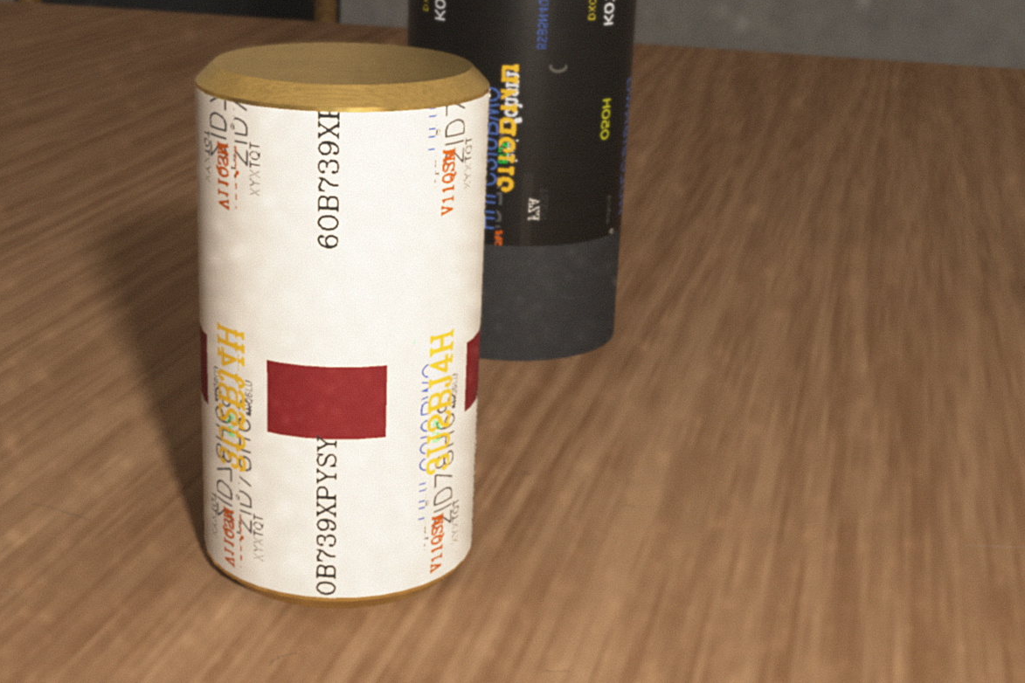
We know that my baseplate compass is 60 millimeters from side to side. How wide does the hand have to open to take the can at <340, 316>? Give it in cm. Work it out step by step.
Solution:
Distance from the camera ≈ 35.9 cm
Endpoints: (200, 325), (480, 325)
Span in pixels = 480 - 200 = 280 px
Focal length ≈ 1570 px
Physical span = distance from the camera · span in pixels / focal length = 35.9 · 280 / 1570 = 6.4 cm
